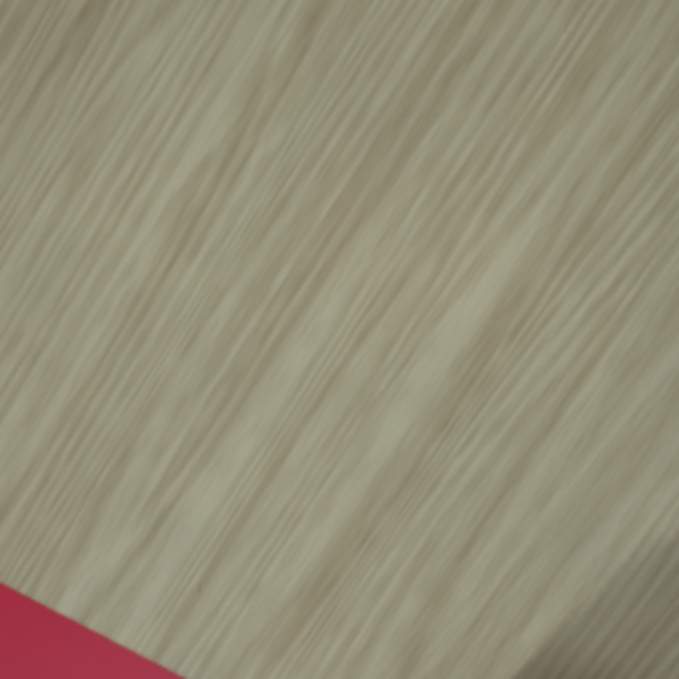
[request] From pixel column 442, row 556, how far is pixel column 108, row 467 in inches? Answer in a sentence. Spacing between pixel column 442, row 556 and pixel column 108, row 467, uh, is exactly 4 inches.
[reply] The stated value is 4 inches.
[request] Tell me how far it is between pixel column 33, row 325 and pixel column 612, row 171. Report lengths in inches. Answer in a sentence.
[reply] I get 7 inches.
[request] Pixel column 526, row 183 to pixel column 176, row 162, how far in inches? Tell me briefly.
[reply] Straight line: 4 inches.
